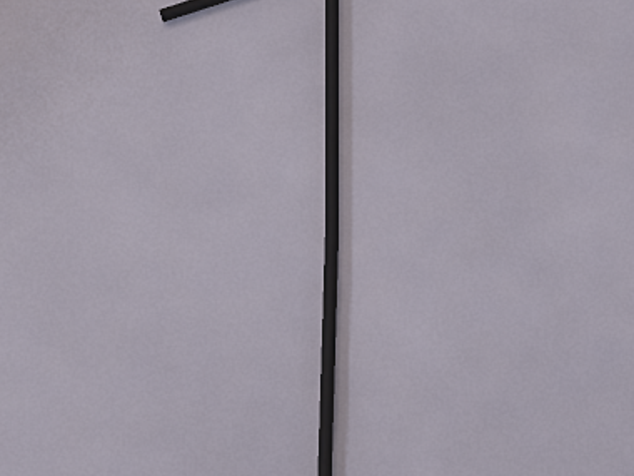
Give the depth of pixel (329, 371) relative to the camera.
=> 573 mm.
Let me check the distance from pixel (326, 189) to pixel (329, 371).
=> 42 mm.
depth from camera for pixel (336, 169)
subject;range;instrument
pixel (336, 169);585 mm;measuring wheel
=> 585 mm.
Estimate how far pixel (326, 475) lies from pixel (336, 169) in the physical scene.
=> 69 mm.
